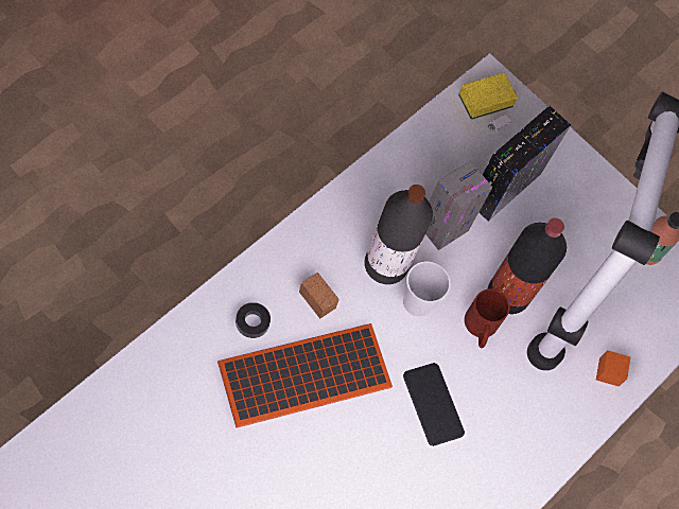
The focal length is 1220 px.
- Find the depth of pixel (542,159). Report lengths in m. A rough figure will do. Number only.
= 2.4
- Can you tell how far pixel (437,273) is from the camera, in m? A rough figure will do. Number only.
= 2.3
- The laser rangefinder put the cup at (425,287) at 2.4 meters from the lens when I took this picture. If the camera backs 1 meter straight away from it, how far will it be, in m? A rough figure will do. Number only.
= 3.4
